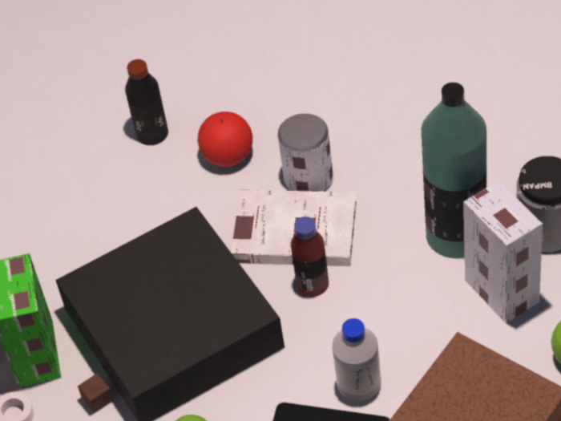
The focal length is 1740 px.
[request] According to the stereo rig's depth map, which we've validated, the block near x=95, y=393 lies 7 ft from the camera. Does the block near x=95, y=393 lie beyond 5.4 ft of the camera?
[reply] yep
